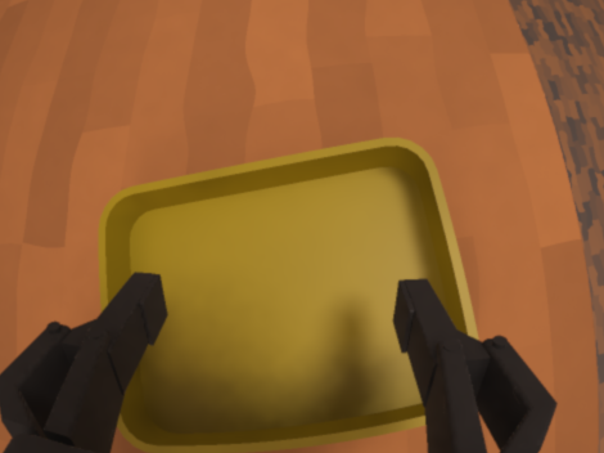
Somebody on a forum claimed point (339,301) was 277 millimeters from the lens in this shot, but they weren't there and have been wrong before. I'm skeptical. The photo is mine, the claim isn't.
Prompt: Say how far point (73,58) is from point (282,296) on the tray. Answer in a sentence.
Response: They're about 243 millimeters apart.

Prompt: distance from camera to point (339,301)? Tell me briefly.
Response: Looks like 201 millimeters.

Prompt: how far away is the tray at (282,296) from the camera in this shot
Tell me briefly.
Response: Approximately 204 millimeters.

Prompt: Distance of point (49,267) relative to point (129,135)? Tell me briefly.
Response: Approximately 99 millimeters.

